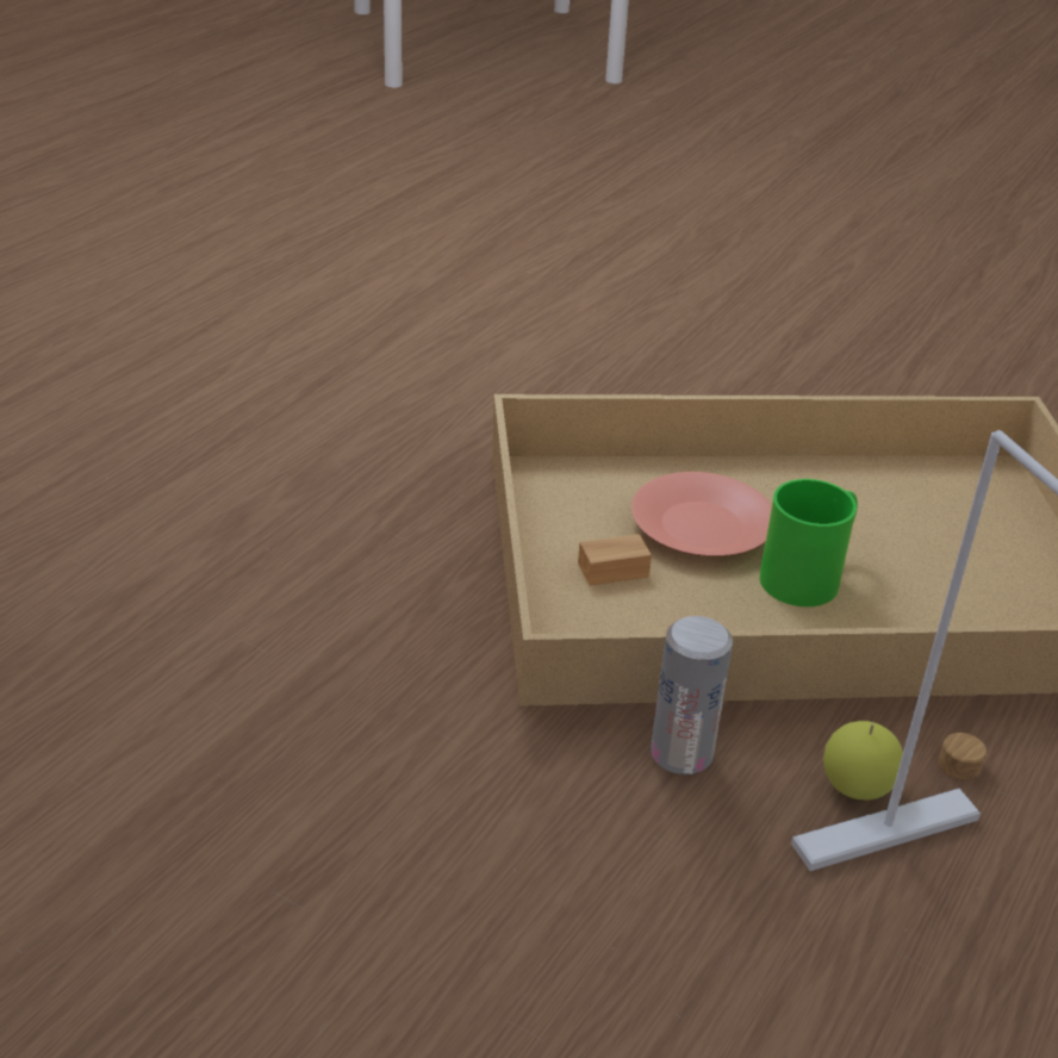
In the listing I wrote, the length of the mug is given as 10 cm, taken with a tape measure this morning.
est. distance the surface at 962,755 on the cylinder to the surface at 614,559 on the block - 31 cm
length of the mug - 10 cm
